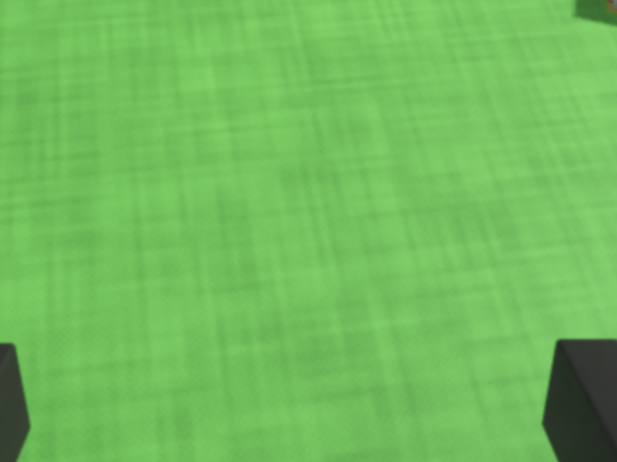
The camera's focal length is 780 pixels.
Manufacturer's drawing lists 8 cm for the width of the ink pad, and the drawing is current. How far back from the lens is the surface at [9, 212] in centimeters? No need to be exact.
21 cm, roughly.
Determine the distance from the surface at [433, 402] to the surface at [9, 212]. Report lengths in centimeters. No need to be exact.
Looks like 12 cm.
